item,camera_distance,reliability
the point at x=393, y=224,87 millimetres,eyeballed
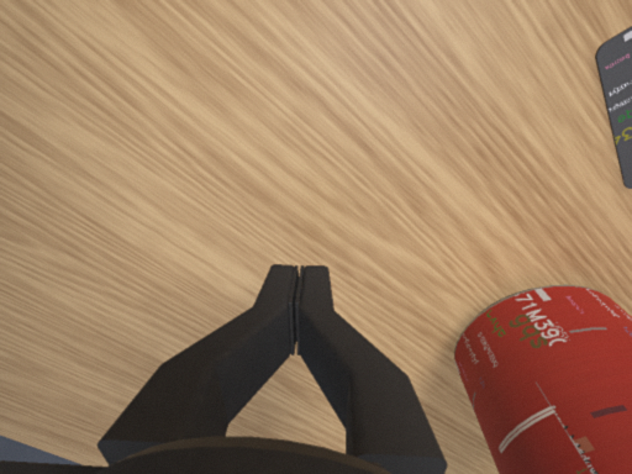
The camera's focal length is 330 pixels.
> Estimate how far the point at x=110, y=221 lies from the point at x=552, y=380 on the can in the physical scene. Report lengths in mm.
About 170 millimetres
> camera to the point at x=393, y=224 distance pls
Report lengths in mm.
About 127 millimetres
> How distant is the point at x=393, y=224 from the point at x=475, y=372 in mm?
About 72 millimetres
